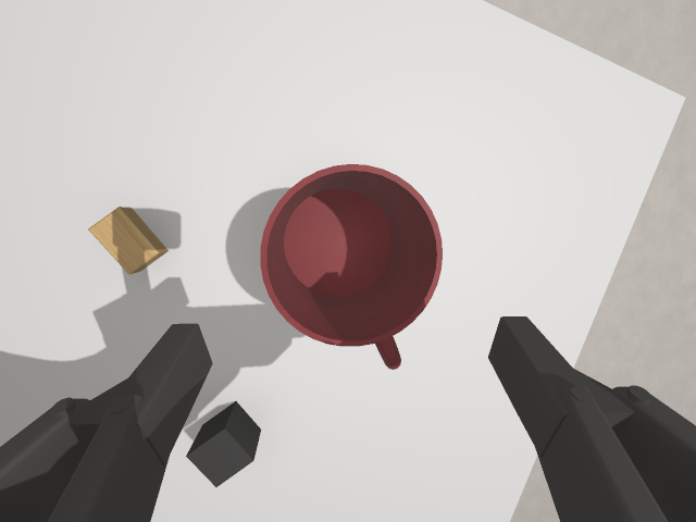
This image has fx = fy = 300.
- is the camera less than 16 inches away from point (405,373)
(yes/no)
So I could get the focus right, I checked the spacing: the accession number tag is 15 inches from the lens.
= Yes.
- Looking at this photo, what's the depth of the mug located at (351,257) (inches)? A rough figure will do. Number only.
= 9
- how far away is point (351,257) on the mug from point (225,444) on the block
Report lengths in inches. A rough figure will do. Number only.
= 6
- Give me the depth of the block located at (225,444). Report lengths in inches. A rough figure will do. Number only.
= 9
